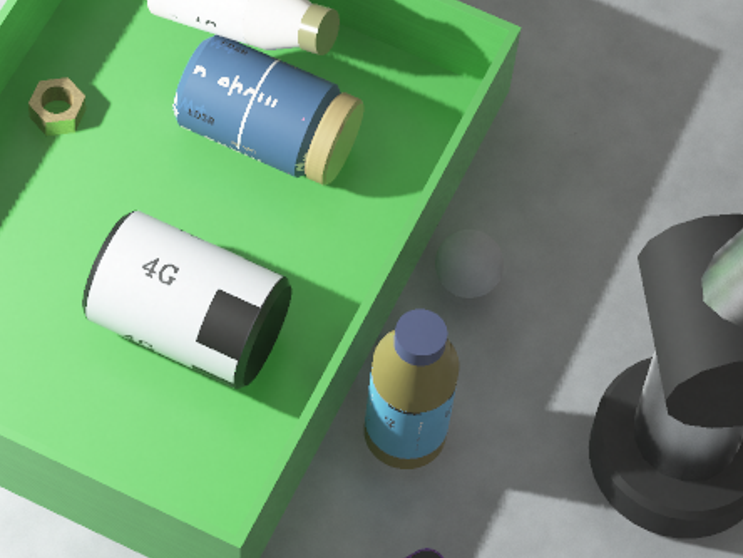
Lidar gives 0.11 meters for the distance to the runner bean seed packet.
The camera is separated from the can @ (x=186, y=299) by 1.7 meters.
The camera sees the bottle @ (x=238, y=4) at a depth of 1.8 meters.
